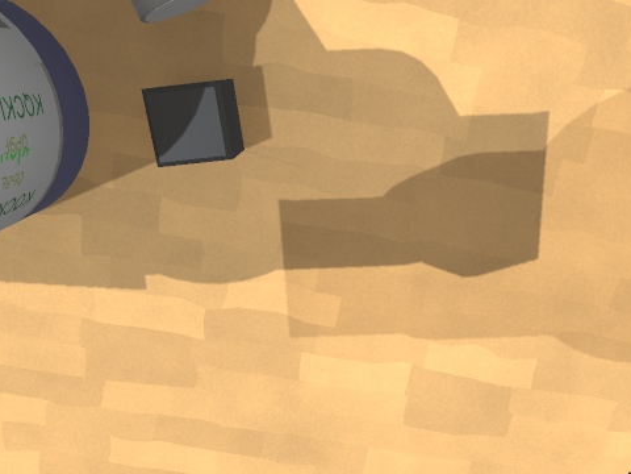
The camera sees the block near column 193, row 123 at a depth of 13.5cm.
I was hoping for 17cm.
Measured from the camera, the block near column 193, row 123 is 13.5cm away.
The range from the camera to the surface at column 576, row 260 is 16cm.
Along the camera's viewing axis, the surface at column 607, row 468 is 18cm out.
